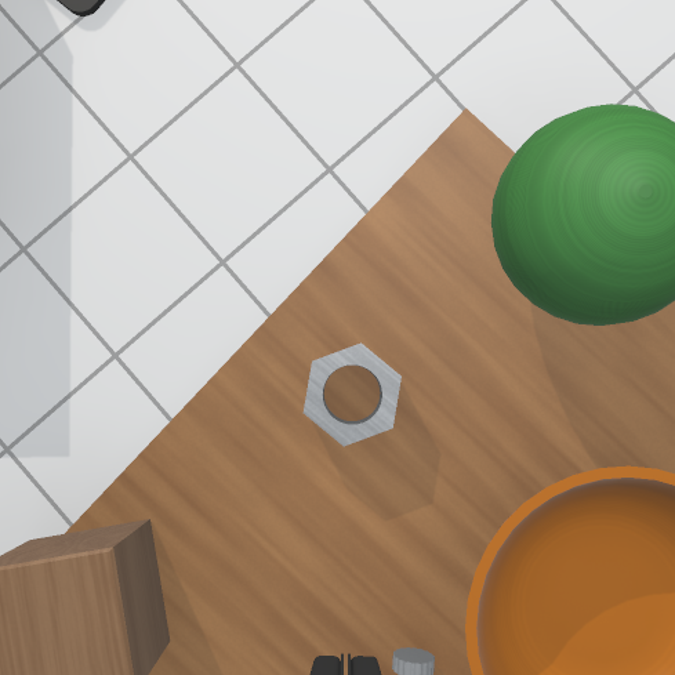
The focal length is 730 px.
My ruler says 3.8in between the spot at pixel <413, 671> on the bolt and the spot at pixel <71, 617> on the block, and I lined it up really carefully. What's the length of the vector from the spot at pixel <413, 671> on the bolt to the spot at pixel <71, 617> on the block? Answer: 3.8in, as you mentioned.
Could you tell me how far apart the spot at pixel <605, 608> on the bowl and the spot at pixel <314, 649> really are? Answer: I get 3.5in.
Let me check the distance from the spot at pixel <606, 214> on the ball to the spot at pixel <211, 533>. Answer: Straight line: 5.7in.
